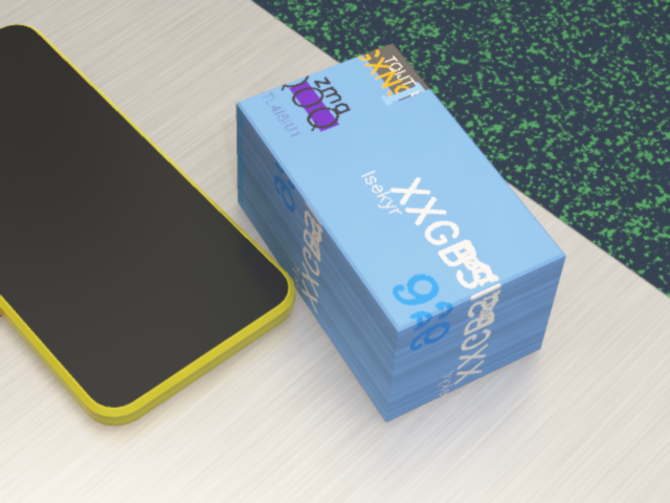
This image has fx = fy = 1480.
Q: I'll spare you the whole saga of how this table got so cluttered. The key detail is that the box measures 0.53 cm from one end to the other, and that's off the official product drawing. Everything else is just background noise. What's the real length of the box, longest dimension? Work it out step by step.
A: 0.53 cm can't be right, so I'll go by the picture.
Distance from the camera ≈ 43.0 cm
Edge pixels: (300, 78), (496, 369)
Span in the image = √((496 - 300)² + (369 - 78)²) = 351 px
Real span = distance from the camera × span in the image / focal length = 43.0 × 351 / 1480 = 10.2 cm
